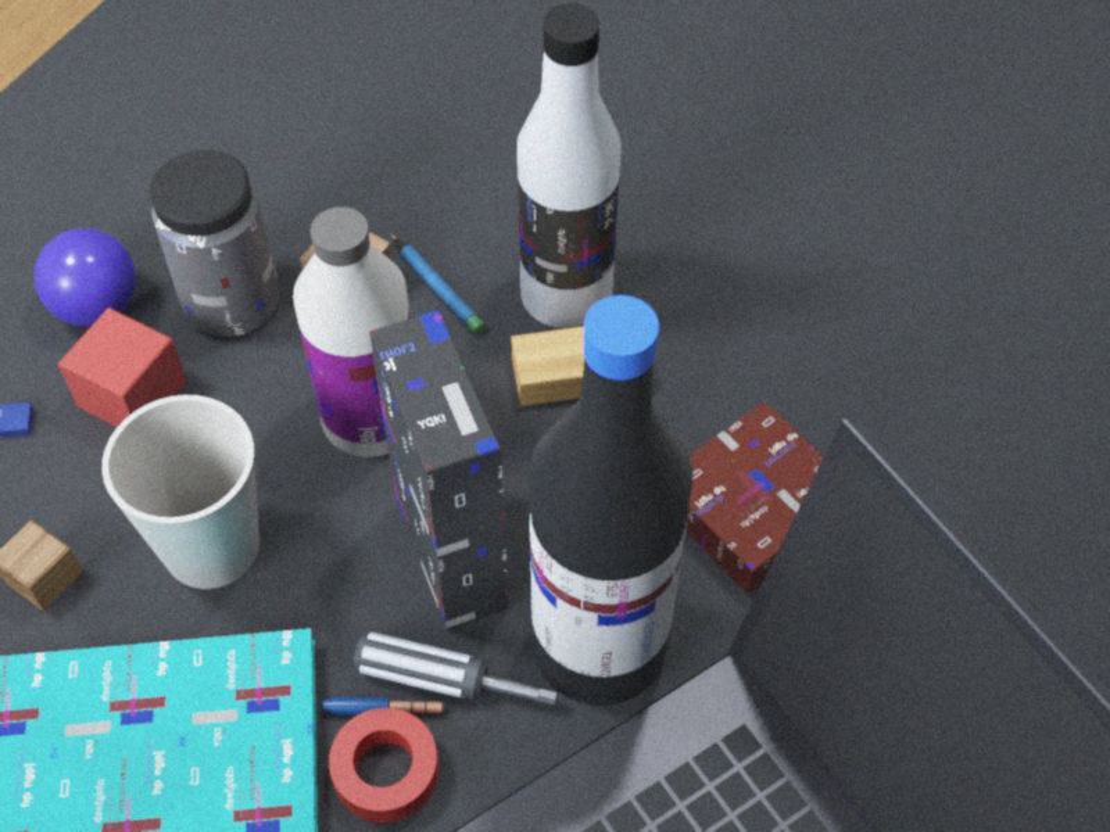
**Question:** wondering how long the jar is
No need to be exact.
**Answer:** About 5 in

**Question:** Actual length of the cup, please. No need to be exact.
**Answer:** About 4 in

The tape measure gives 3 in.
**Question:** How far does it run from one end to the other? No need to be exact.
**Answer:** 3 in

